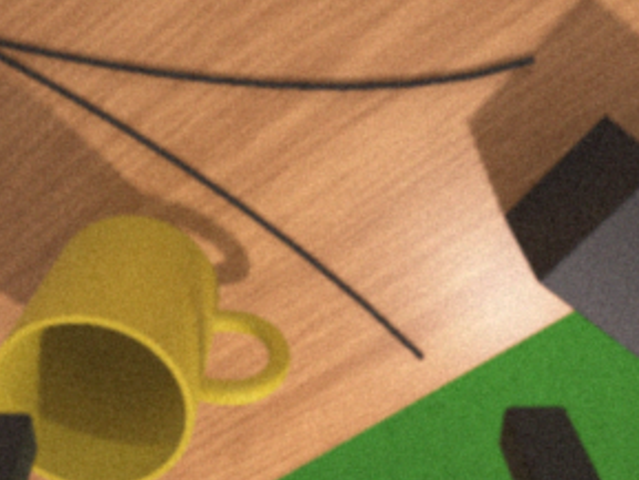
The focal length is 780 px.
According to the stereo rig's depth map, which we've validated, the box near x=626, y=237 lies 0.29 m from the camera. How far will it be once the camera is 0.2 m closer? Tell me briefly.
It works out to 0.09 m.
